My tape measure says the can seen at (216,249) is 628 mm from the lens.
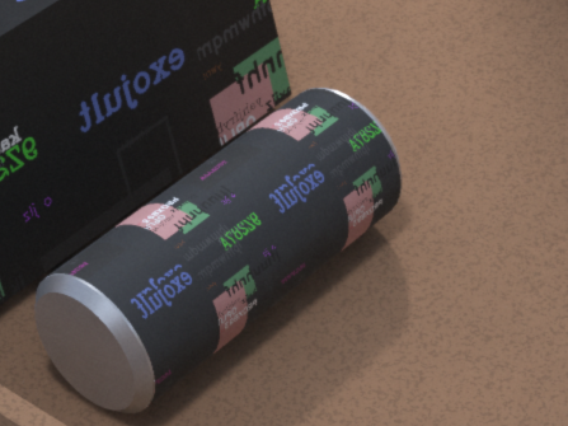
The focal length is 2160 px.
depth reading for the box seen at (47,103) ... 664 mm
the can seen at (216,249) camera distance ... 628 mm
